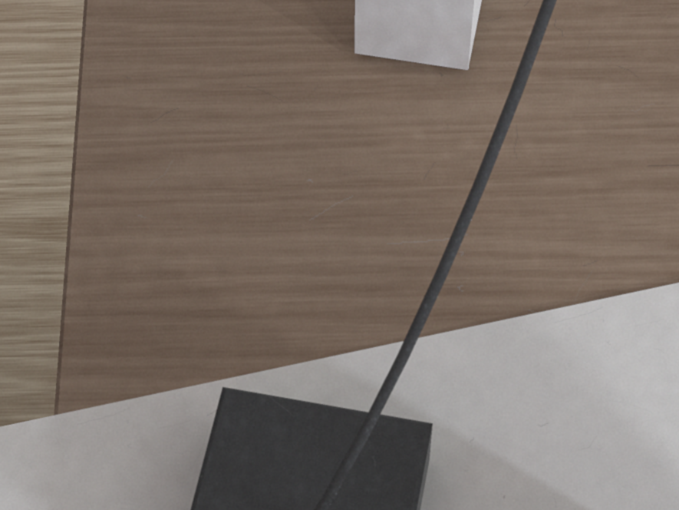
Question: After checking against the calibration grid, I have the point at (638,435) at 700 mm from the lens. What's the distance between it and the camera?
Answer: 700 mm

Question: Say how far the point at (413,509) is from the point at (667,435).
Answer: approx. 119 mm

